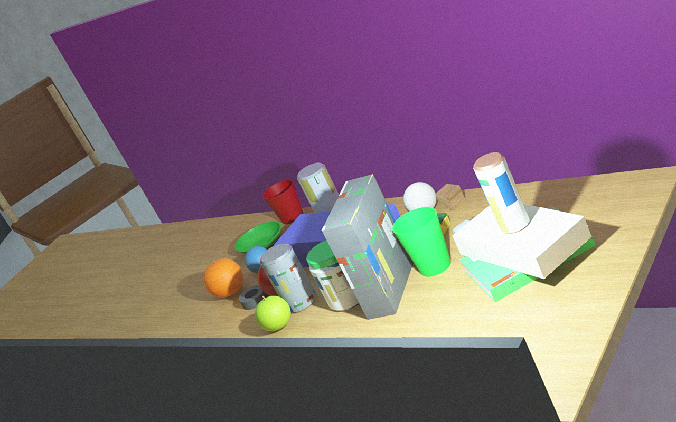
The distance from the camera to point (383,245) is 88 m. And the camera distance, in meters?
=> I think there's been a mix-up: it looks like 1.73 m, not 88 m.
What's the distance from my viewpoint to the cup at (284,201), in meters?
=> Close to 2.19 m.
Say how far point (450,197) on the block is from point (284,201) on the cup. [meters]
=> They're about 0.43 m apart.
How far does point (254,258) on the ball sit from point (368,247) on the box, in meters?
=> I get 0.43 m.
